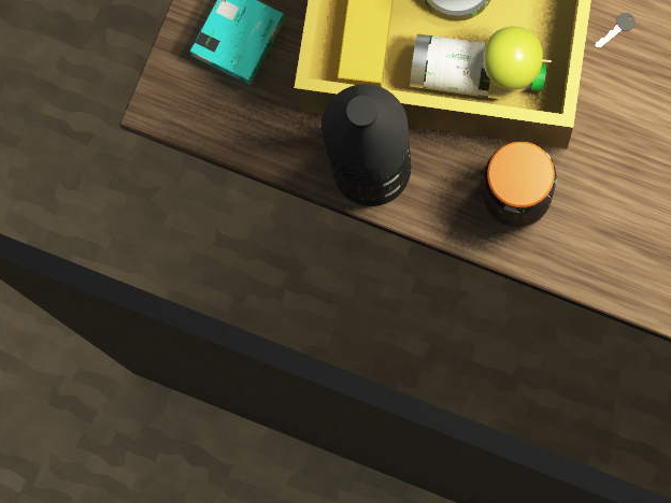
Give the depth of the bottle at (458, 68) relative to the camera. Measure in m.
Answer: Around 2.55 meters.
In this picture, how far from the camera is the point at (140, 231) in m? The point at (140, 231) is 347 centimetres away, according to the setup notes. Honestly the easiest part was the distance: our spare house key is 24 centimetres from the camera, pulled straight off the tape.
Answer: 3.47 meters.
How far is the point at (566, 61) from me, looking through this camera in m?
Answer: Around 2.61 meters.
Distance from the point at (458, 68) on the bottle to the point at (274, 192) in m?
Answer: Around 0.95 meters.
